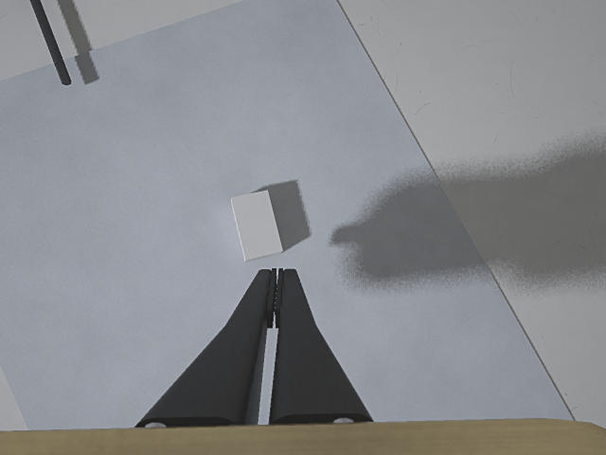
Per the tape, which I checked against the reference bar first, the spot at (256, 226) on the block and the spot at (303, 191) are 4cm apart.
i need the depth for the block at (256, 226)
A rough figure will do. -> roughly 20cm
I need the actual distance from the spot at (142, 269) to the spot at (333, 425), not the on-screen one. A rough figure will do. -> roughly 16cm
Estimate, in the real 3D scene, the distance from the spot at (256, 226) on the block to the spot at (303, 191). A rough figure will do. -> 4cm
